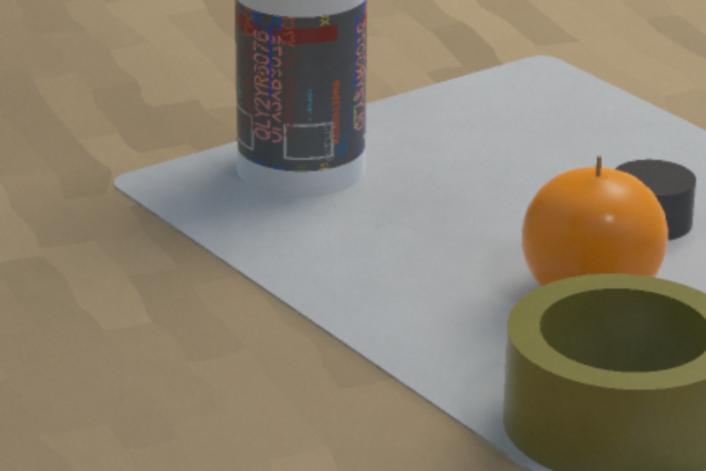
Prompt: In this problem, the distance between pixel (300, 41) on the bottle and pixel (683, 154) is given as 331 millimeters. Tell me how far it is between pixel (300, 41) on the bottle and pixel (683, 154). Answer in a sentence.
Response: The vector from pixel (300, 41) on the bottle to pixel (683, 154) has a length of 331 millimeters.

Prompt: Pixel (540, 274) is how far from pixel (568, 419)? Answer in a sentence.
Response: Going straight from pixel (568, 419) to pixel (540, 274) covers 200 millimeters.

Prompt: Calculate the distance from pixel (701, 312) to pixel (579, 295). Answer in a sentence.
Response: From pixel (701, 312) to pixel (579, 295) it is 78 millimeters.

